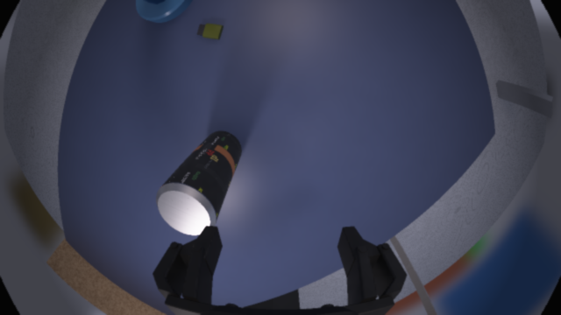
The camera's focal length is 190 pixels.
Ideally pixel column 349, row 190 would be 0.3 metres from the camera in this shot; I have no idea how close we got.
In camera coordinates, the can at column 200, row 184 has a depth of 0.13 metres.
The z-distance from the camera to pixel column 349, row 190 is 0.28 metres.
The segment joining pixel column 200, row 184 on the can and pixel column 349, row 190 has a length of 0.23 metres.
